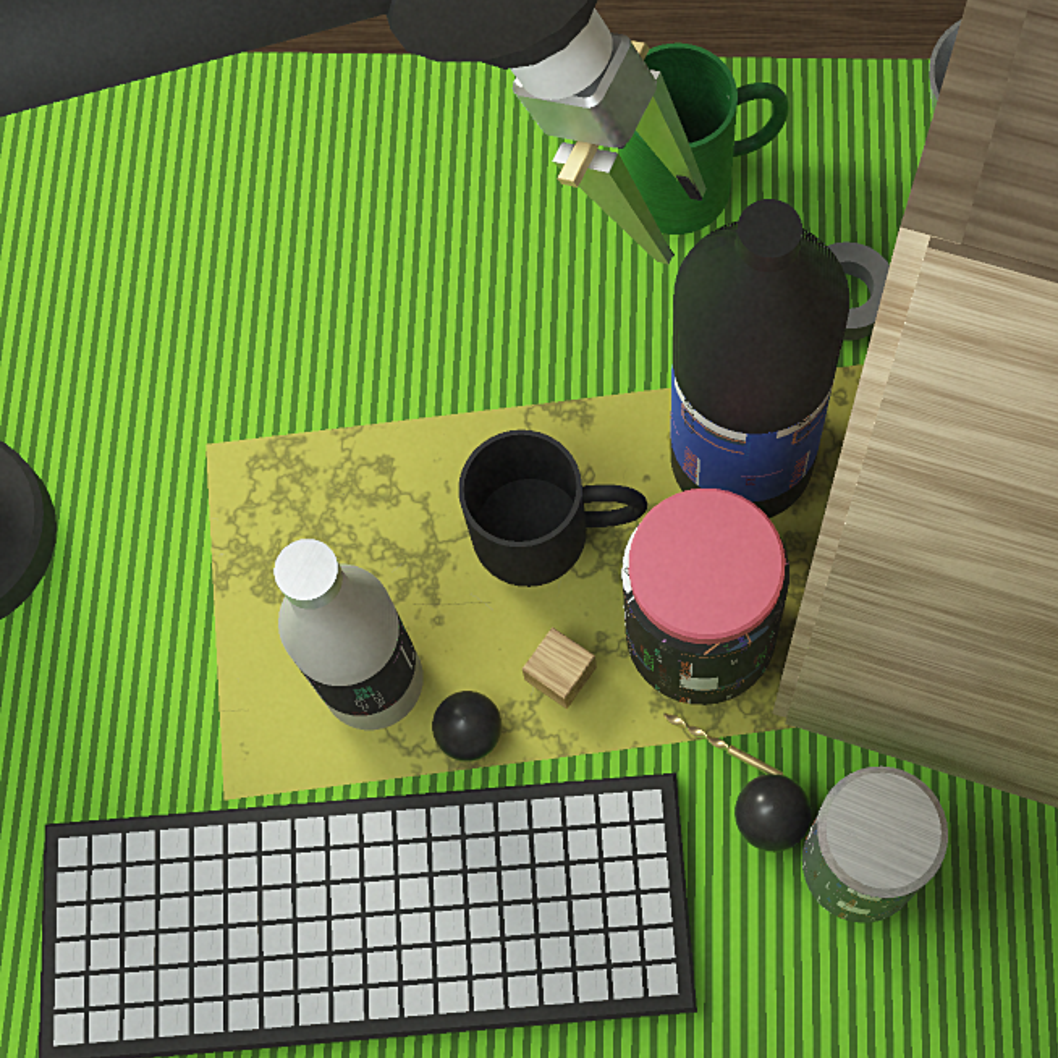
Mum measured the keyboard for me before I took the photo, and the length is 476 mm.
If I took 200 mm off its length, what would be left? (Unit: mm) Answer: 276 mm
